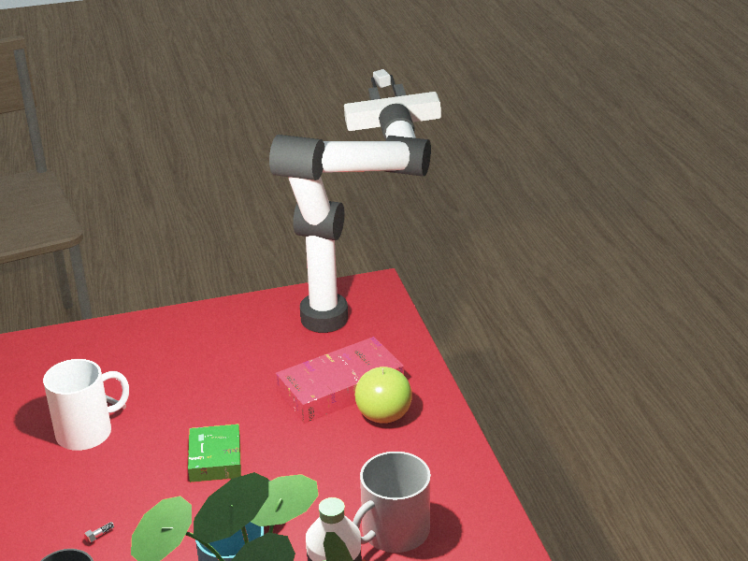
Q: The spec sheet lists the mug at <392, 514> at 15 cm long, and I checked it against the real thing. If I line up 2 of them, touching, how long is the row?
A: That comes to 30 cm.
